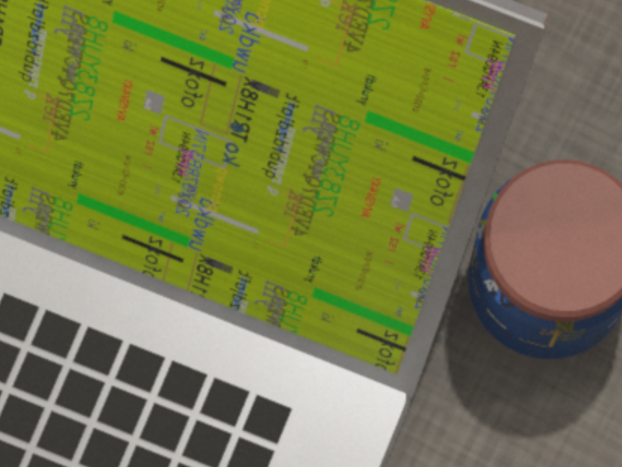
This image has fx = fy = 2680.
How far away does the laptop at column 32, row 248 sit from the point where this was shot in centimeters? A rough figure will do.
113
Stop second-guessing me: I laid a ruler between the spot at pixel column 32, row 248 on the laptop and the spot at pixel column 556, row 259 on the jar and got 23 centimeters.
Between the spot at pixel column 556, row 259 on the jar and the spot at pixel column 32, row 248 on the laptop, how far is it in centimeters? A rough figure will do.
23
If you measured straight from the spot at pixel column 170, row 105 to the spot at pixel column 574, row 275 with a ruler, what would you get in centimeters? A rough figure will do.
17
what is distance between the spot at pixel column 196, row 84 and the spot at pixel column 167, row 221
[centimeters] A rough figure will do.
8
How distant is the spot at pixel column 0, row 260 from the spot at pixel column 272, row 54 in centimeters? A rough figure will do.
18
